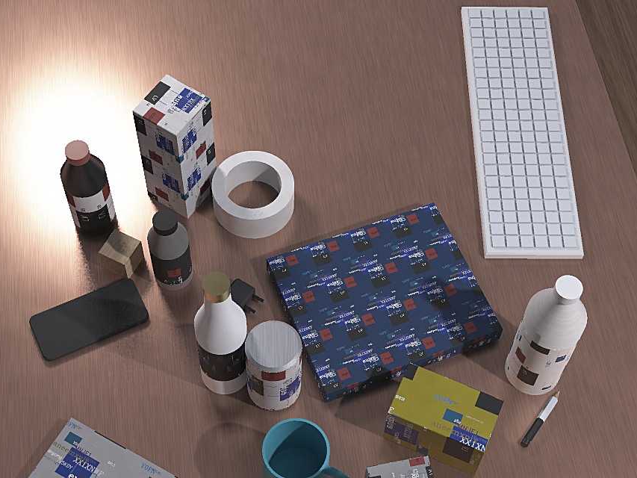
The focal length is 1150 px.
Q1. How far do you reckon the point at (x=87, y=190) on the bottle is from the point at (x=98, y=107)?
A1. Straight line: 0.24m.

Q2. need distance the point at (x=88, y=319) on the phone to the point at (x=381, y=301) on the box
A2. roughly 0.37m

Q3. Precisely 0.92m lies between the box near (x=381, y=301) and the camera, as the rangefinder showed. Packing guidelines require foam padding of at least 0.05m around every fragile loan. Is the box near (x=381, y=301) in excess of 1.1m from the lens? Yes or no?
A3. No.

